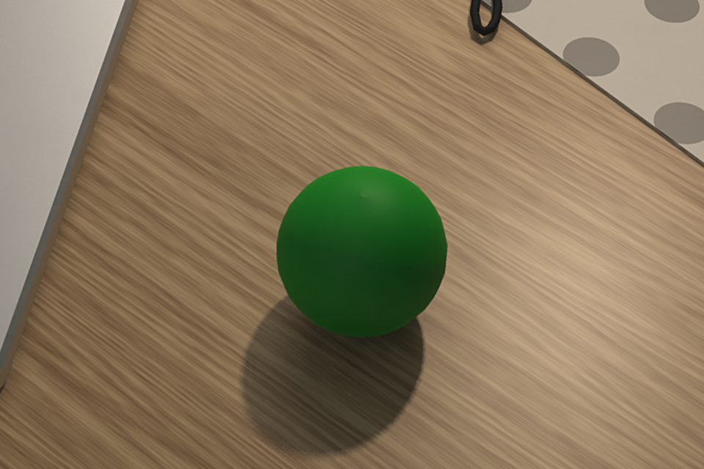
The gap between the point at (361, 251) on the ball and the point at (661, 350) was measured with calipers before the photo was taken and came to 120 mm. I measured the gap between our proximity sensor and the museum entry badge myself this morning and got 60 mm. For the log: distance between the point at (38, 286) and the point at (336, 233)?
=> 119 mm.
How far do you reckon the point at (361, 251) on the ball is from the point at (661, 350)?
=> 120 mm.
